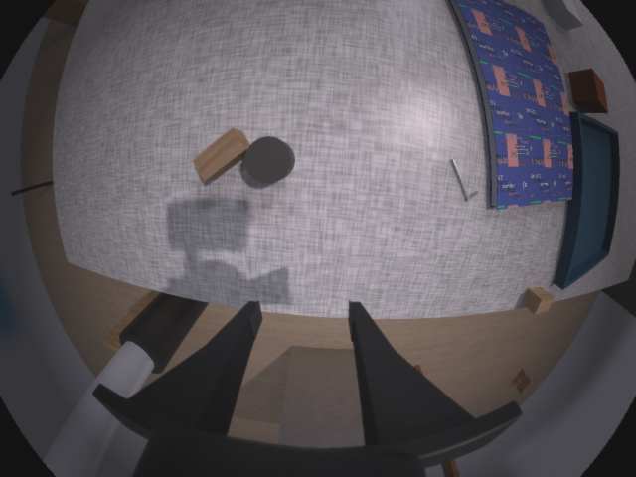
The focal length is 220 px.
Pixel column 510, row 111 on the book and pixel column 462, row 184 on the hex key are 9 cm apart.
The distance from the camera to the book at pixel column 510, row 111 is 12 cm.
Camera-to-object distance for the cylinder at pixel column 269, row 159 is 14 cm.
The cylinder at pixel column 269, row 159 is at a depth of 14 cm.
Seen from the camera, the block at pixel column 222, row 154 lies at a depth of 14 cm.
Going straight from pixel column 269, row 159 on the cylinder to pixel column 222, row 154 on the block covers 4 cm.
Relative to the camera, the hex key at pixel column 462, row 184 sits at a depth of 16 cm.
